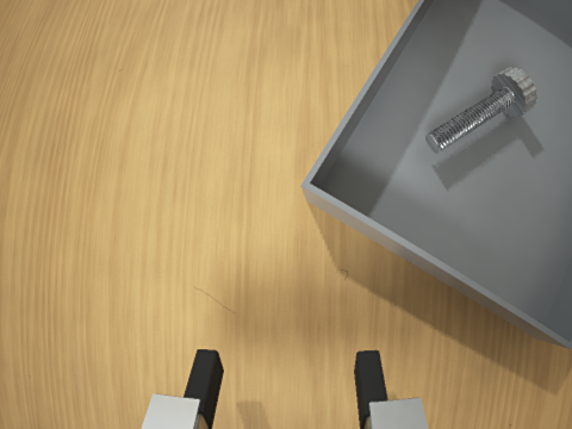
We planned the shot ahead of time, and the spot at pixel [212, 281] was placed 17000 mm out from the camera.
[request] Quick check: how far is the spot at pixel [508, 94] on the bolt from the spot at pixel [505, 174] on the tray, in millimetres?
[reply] 39 mm
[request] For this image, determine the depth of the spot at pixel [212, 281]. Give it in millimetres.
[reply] It looks closer to 159 mm, so I'd double-check that 17000 mm.
